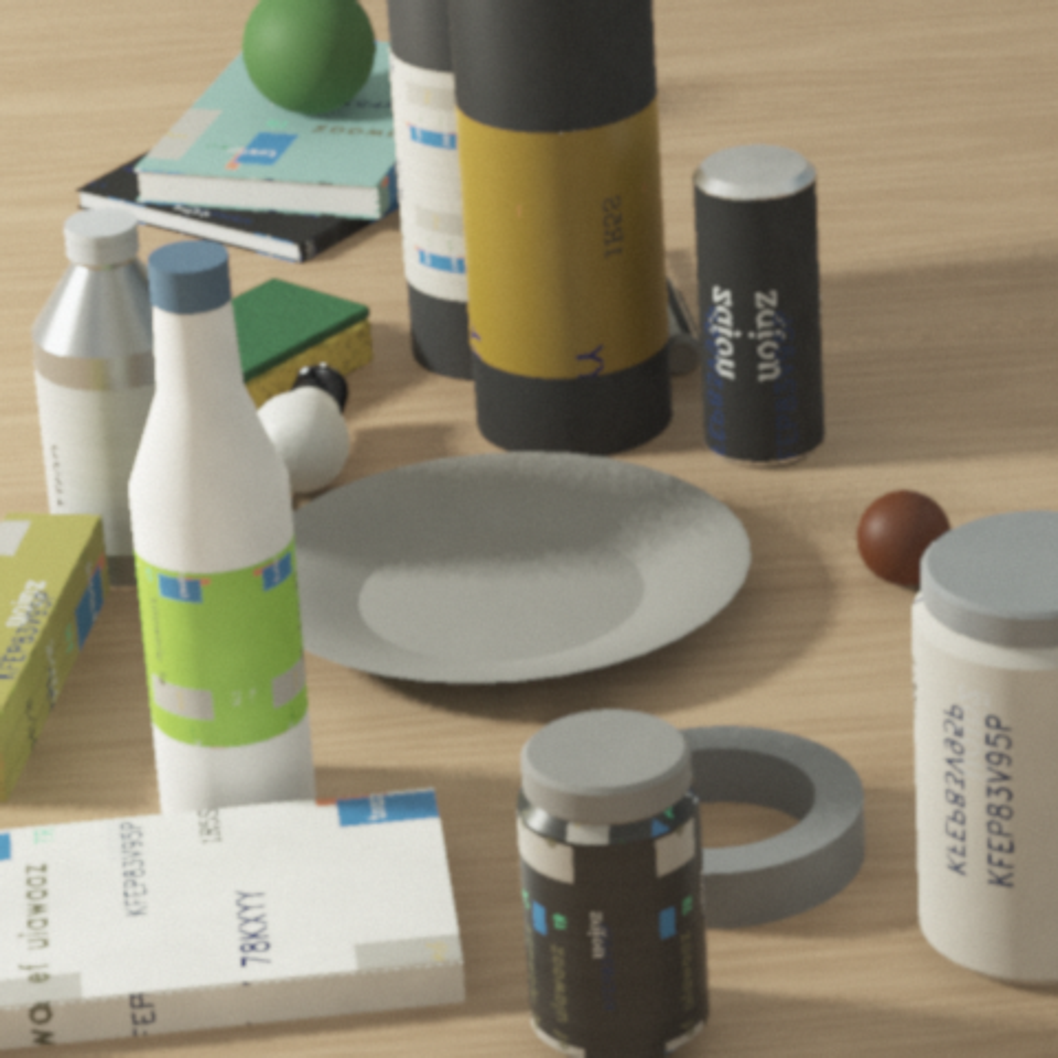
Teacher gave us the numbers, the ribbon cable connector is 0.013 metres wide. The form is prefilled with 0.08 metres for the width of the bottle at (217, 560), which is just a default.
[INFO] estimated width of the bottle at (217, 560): 0.06 metres
